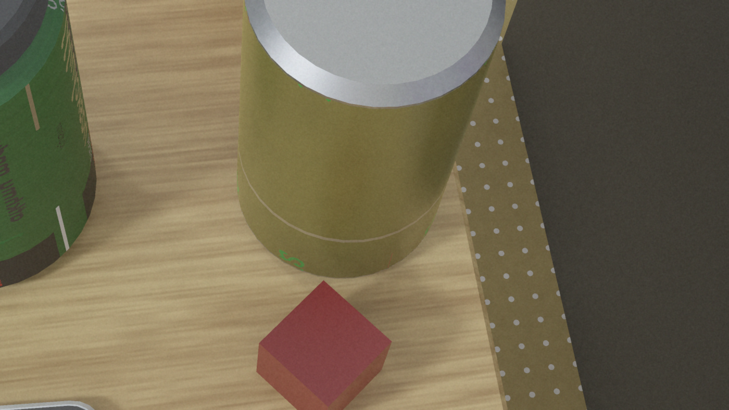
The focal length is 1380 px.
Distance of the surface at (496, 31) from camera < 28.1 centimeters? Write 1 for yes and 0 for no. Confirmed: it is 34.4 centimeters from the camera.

0

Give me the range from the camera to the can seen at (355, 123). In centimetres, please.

about 34.1 centimeters

